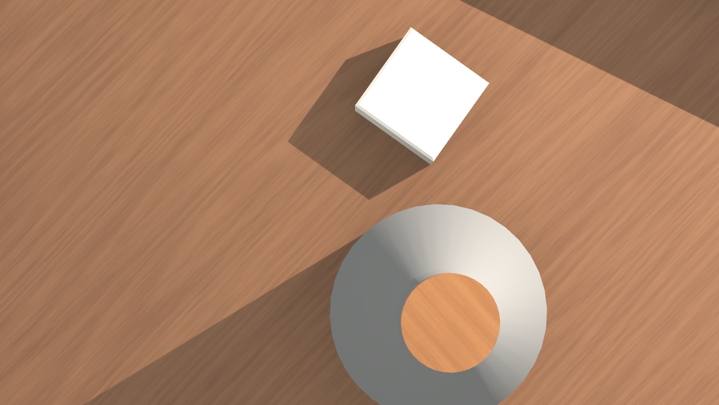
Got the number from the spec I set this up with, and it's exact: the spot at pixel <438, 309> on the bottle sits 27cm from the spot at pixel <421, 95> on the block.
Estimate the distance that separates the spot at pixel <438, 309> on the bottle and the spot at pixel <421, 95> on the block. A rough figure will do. 27cm
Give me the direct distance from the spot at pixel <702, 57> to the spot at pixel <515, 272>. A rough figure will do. 24cm
